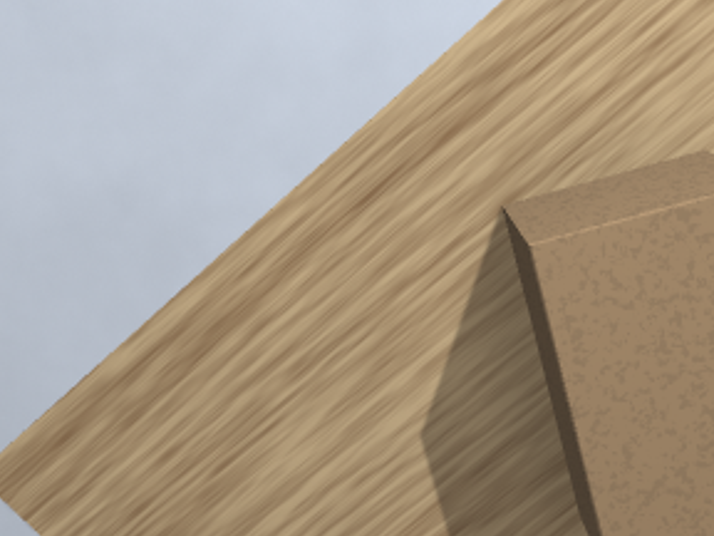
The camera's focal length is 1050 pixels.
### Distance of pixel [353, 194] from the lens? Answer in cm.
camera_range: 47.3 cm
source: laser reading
47.3 cm.

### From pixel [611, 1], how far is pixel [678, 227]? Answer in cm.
11.3 cm.

